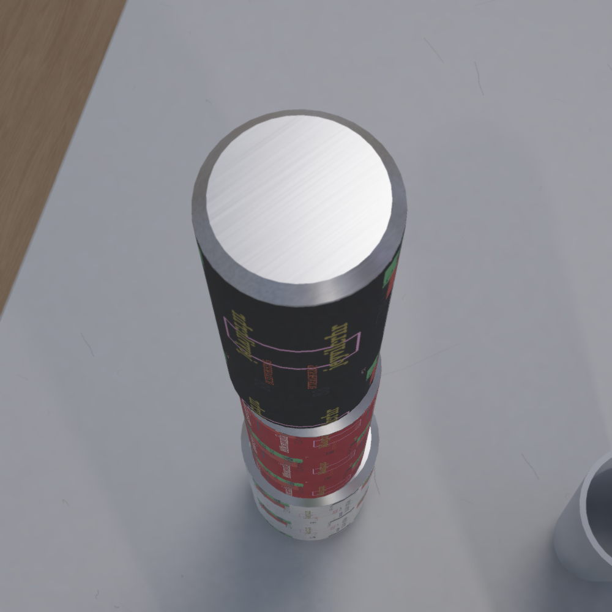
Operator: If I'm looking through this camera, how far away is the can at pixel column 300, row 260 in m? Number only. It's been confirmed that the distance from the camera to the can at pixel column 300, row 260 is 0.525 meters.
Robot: 0.525
